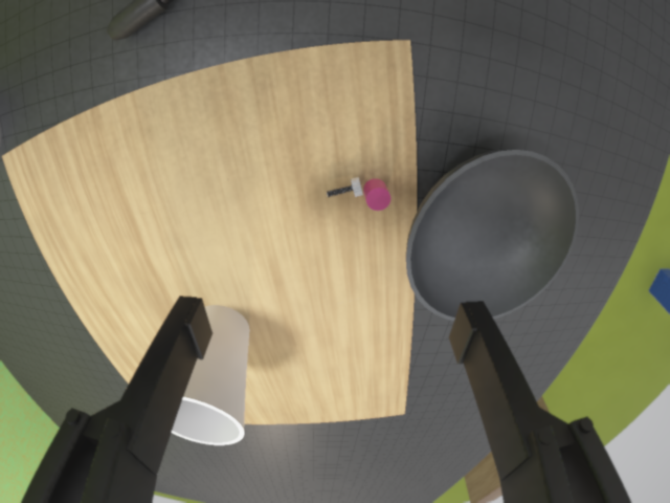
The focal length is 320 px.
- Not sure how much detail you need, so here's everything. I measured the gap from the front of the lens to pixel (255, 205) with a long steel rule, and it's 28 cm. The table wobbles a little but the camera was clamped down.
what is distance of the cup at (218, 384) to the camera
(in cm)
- 25.2cm from the camera.
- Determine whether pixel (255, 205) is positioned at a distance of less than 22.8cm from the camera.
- No.
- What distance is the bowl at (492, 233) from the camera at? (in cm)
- The depth is 29.5cm.
